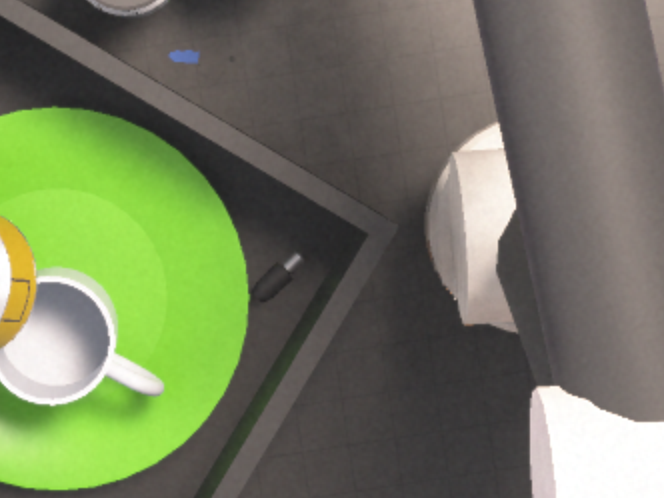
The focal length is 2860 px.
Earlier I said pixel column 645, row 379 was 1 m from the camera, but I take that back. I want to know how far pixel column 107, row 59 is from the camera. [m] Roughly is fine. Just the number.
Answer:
1.6
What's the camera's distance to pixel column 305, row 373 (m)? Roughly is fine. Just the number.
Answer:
1.7
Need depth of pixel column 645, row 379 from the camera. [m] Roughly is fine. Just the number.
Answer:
1.3
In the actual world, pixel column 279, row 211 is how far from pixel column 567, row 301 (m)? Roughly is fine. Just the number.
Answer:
0.5
